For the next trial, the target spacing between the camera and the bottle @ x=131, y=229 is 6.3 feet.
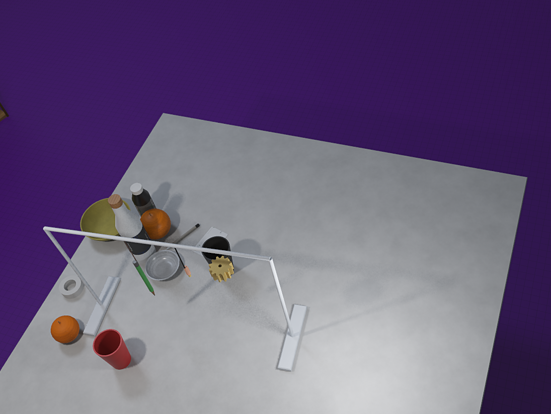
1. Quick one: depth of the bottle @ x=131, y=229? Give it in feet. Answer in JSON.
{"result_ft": 5.2}
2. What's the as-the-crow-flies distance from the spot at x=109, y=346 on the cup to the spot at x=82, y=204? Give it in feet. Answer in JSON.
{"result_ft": 4.8}
